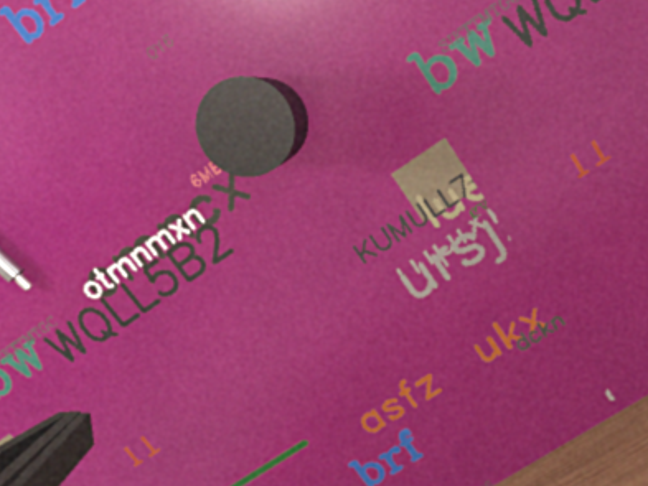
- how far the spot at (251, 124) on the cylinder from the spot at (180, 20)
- about 9.8 cm
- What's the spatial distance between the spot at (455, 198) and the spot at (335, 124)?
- about 8.7 cm
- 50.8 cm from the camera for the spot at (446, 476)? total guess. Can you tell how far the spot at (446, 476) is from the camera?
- about 49.3 cm
